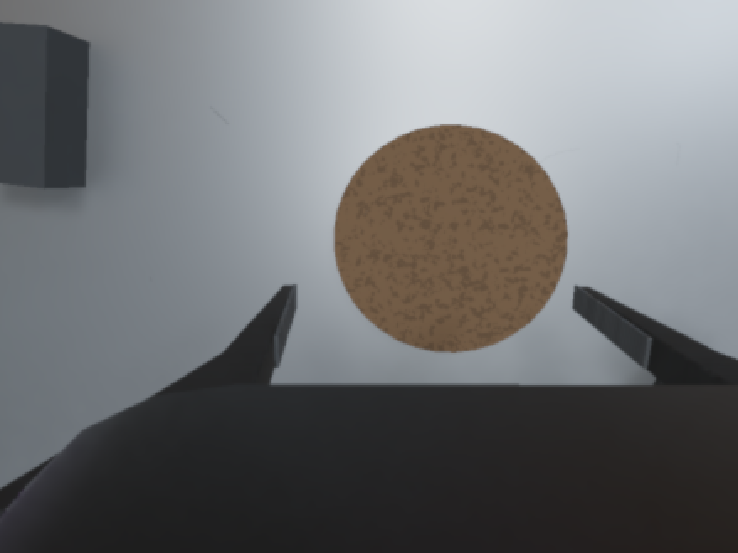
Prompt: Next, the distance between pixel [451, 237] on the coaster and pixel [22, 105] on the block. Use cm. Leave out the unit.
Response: 19.3

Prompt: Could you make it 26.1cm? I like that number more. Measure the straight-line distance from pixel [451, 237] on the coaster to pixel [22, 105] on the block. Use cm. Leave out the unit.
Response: 19.3

